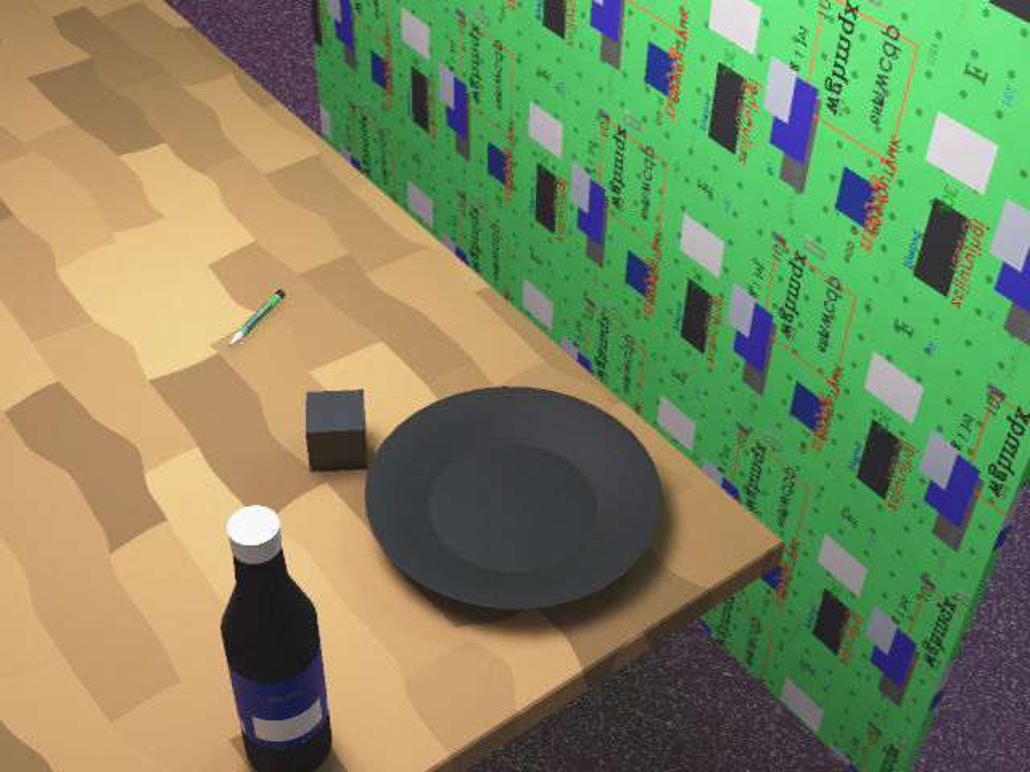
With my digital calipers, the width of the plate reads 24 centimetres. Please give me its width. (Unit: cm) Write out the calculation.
Actual size ~ 24.0 cm (given)
Answer: 24.0 cm
